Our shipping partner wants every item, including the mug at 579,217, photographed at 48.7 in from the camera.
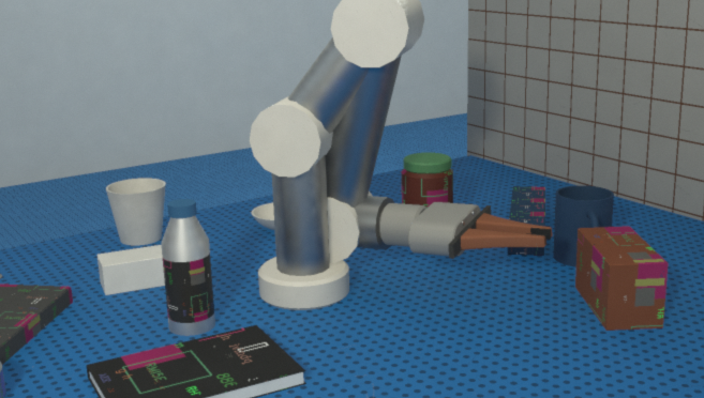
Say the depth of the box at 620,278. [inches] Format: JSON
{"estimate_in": 38.2}
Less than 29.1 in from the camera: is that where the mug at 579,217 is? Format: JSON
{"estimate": false}
